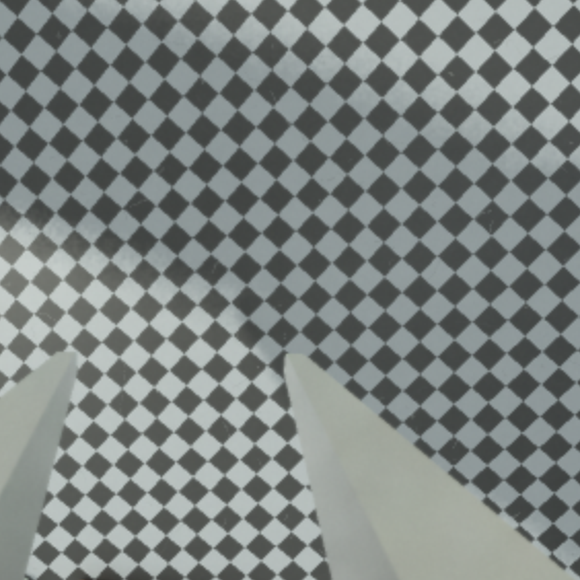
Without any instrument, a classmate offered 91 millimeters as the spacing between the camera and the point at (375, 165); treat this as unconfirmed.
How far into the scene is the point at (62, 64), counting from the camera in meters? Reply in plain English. The camera sees the point at (62, 64) at a depth of 0.203 metres.
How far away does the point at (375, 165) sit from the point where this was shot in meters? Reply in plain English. Relative to the camera, the point at (375, 165) sits at a depth of 0.228 metres.
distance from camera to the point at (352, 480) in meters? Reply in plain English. The distance between the lens and the point at (352, 480) is 0.088 metres.
